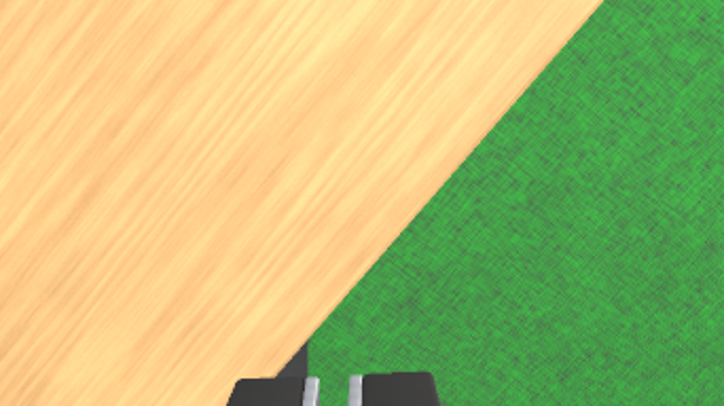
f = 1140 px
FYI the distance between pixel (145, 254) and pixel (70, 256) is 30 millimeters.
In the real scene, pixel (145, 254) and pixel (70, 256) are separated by 30 millimeters, point to point.
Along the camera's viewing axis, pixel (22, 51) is 444 millimeters out.
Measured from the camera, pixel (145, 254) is 480 millimeters away.
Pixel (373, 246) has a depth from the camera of 484 millimeters.
